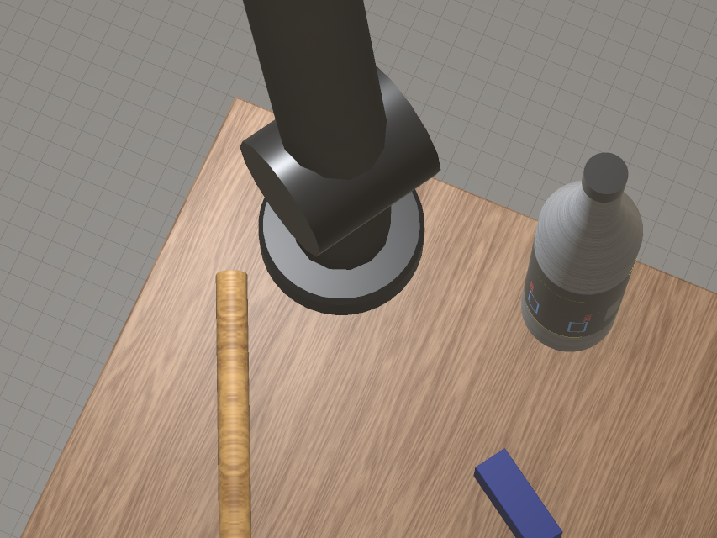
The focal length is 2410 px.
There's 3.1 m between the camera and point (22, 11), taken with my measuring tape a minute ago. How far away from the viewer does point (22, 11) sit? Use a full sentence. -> The z-distance from the camera to point (22, 11) is 3.1 m.
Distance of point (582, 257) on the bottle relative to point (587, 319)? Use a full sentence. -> A string stretched from point (582, 257) on the bottle to point (587, 319) would measure 0.14 m.
